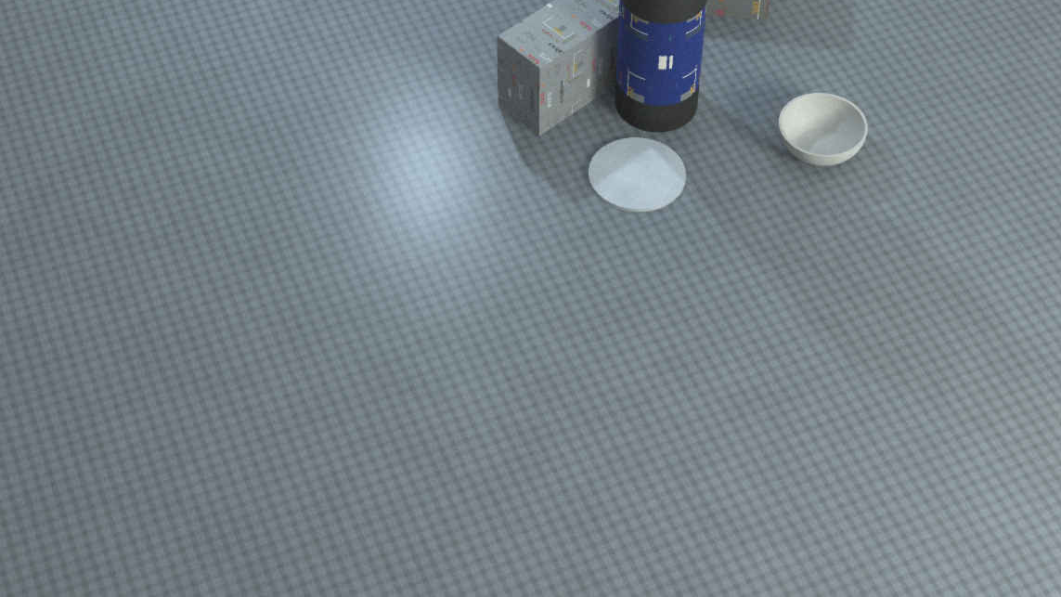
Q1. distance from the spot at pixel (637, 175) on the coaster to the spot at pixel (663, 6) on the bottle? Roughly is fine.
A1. 0.2 m

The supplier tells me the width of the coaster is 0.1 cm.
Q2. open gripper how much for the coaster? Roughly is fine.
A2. That 0.1 cm doesn't fit this picture. I'd estimate 0.1 m.

